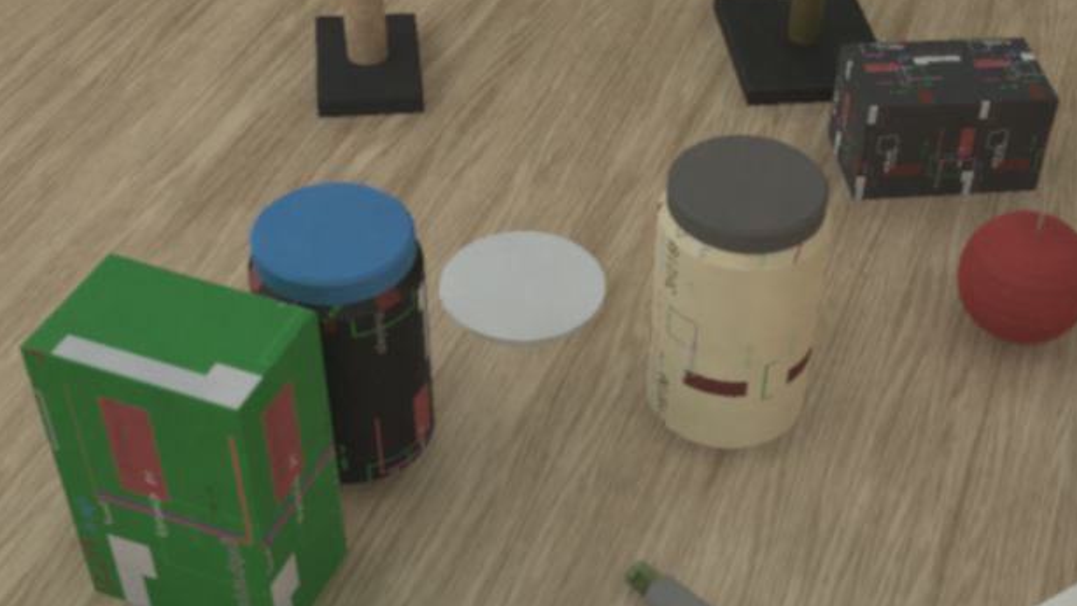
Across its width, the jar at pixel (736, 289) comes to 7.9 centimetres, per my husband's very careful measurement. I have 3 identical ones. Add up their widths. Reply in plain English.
It works out to 23.7 centimetres.
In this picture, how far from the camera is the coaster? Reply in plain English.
Depth: 89 centimetres.
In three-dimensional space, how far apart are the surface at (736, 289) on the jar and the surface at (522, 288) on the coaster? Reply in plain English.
It comes to 19.4 centimetres.
